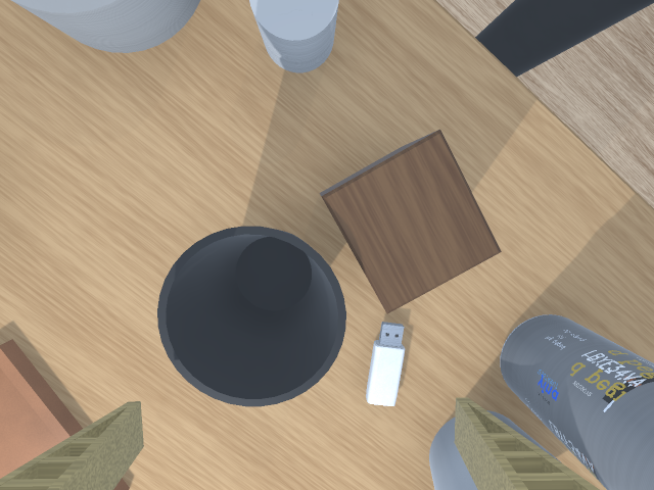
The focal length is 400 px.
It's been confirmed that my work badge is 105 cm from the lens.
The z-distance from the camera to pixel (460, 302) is 23 cm.
